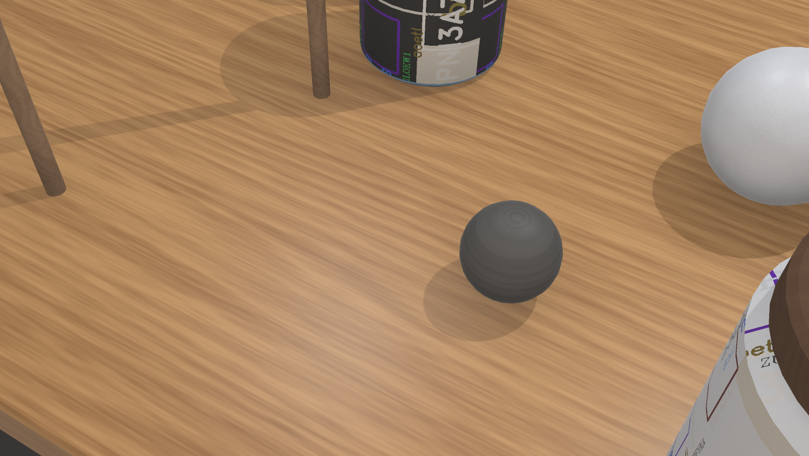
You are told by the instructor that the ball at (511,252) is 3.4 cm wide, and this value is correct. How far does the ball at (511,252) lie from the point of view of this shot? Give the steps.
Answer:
Real size = 3.4 cm, as given
Edges: (474, 215), (547, 288)
Size in pixels = sqrt((547 - 474)**2 + (288 - 215)**2) = 103 px
Focal length ~ 860 px
Depth = focal length * real size / size in pixels = 860 * 3.4 / 103 = 28.4 cm
